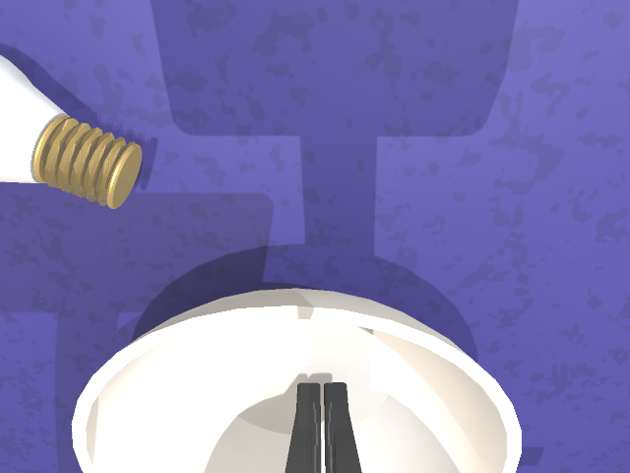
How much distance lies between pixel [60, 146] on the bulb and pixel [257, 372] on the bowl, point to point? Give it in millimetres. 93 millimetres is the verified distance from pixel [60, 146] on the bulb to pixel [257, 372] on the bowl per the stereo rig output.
93 millimetres
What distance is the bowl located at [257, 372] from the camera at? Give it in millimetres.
About 141 millimetres
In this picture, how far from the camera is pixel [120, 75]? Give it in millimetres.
About 96 millimetres
